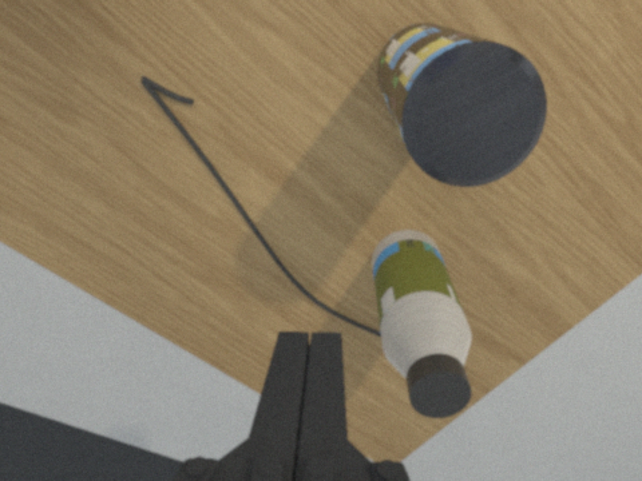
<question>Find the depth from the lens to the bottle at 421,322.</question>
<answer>252 millimetres.</answer>
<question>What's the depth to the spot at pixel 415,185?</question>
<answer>326 millimetres.</answer>
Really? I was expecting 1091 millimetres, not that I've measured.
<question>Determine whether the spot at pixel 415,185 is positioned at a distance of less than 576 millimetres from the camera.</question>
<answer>Yes.</answer>
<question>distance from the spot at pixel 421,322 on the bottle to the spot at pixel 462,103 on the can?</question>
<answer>122 millimetres.</answer>
